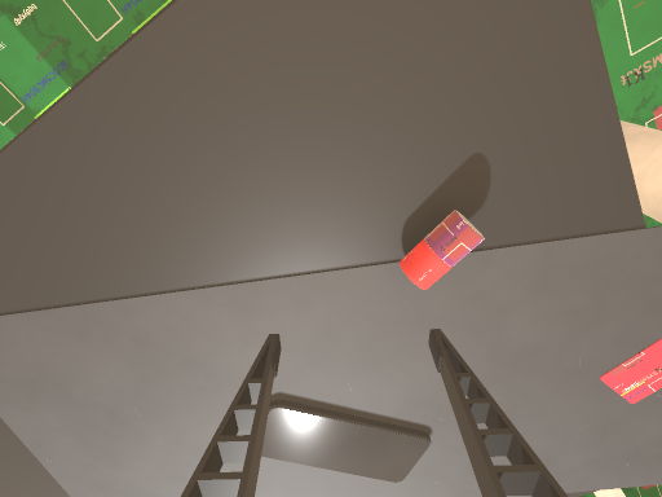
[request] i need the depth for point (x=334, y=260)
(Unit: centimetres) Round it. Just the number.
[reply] 26
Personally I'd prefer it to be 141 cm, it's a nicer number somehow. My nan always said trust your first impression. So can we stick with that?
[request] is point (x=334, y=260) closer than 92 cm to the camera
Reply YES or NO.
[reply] YES
